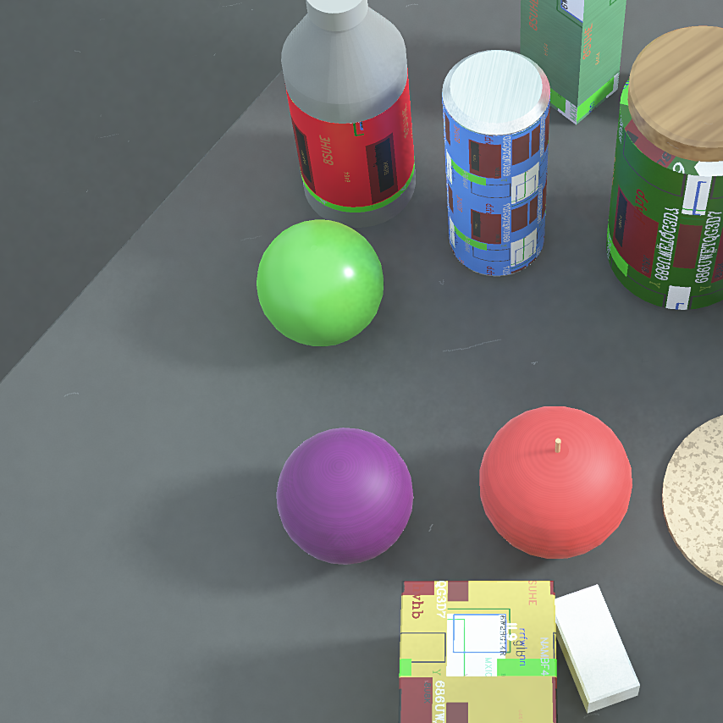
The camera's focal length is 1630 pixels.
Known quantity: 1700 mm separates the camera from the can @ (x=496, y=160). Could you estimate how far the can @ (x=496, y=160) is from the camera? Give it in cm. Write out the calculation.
Depth ≈ 170.0 cm (given)
So the depth is 170.0 cm.
